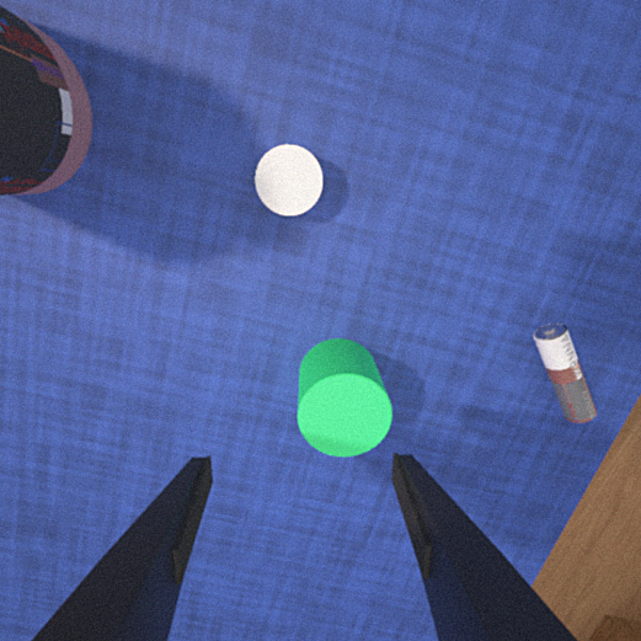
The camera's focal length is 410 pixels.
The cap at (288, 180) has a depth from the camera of 15.6 centimetres.
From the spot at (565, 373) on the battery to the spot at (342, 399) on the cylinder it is 11 centimetres.
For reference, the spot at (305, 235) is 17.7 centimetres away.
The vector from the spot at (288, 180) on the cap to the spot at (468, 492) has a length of 18.6 centimetres.
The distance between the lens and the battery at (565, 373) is 18.7 centimetres.
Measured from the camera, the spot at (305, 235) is 17.7 centimetres away.
